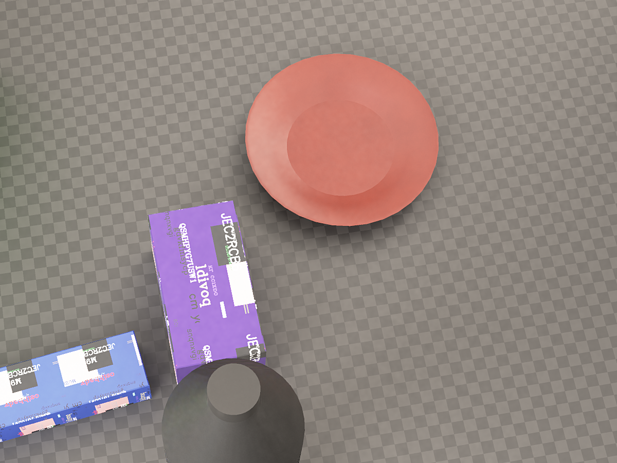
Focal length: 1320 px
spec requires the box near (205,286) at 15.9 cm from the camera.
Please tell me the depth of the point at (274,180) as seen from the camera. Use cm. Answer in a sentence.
Seen from the camera, the point at (274,180) lies at a depth of 111.8 cm.
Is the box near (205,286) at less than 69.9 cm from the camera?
No.
